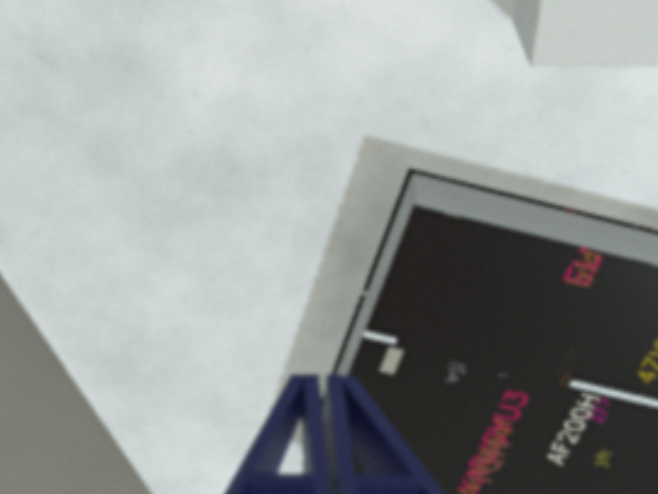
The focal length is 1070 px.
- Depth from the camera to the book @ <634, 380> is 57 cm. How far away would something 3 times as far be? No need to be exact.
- 171 cm
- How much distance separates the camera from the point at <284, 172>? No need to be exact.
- 55 cm
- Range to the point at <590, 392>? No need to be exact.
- 57 cm
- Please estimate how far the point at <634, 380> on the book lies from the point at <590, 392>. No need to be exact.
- 2 cm
